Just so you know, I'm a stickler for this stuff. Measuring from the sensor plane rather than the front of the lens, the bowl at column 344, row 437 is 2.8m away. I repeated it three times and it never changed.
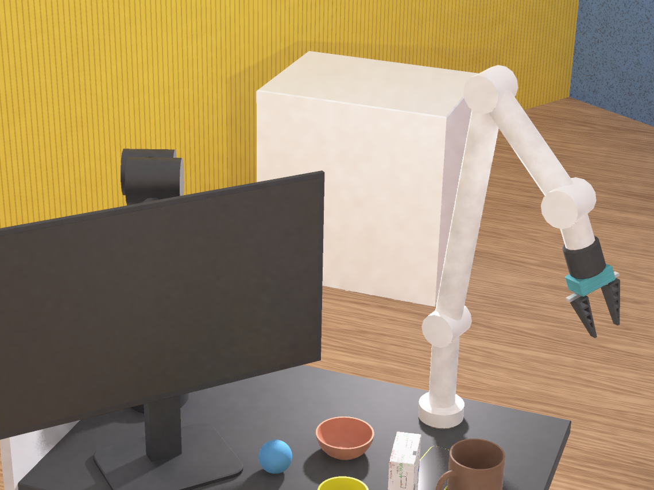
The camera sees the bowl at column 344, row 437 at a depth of 2.8m.
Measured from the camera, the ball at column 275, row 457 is 2.7m away.
